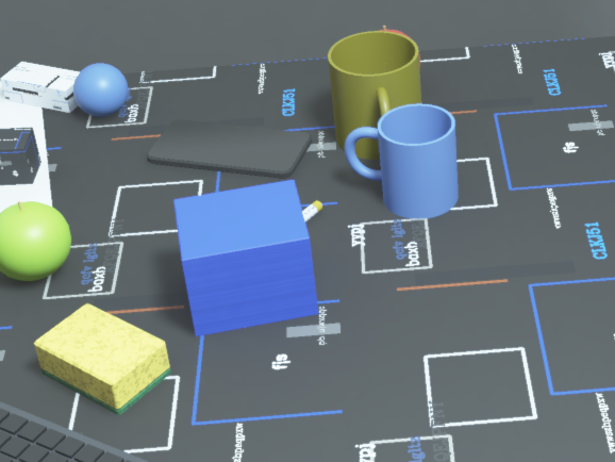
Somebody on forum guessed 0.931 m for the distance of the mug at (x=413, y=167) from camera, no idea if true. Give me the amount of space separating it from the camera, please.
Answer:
1.269 m.
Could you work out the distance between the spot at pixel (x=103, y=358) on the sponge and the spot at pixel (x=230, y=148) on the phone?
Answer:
0.347 m.
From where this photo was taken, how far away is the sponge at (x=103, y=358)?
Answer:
1.136 m.
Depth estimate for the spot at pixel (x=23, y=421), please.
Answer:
1.115 m.
